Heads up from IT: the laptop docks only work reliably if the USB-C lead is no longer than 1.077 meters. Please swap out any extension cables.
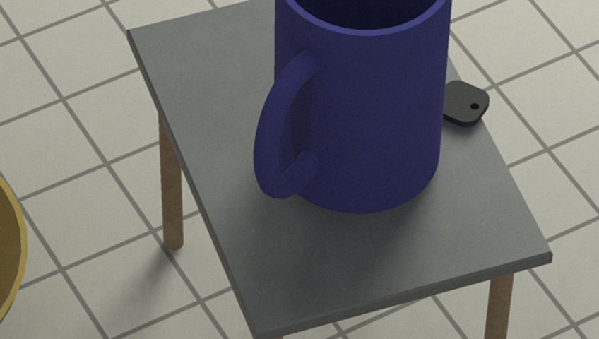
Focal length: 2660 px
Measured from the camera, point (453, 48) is 1.358 meters away.
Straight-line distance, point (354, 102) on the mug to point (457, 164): 0.088 meters.
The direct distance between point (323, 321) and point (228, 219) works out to 0.063 meters.
